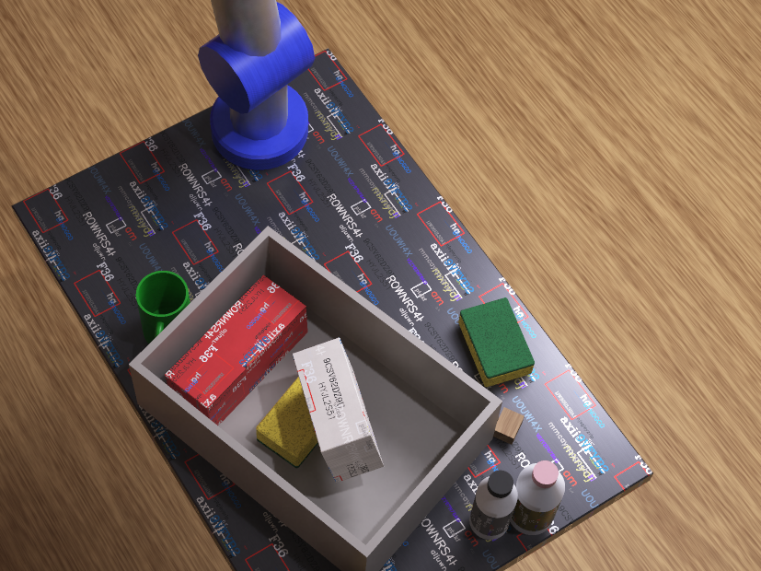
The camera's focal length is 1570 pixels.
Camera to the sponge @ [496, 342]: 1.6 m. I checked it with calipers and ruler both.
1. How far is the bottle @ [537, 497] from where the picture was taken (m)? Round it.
That's 1.5 m.
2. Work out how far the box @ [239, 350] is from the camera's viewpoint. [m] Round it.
That's 1.6 m.
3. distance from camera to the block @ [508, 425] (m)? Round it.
1.6 m.
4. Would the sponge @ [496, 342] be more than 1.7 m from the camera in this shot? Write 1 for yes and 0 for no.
0
